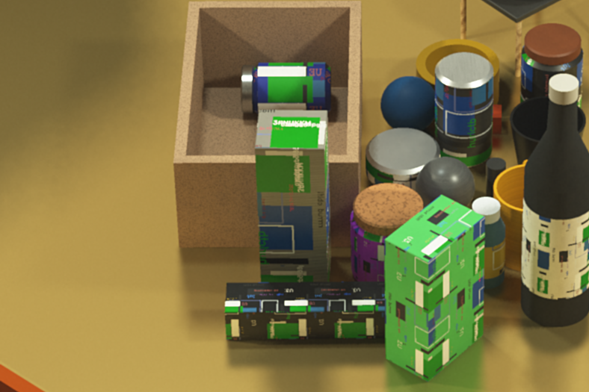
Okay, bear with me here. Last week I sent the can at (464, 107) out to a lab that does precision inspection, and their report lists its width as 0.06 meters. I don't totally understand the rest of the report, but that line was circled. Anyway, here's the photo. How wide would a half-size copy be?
Going by the figure you gave, it's 0.03 meters.
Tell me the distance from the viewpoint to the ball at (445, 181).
The depth is 3.05 meters.
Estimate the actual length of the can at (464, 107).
It's 0.12 meters long.
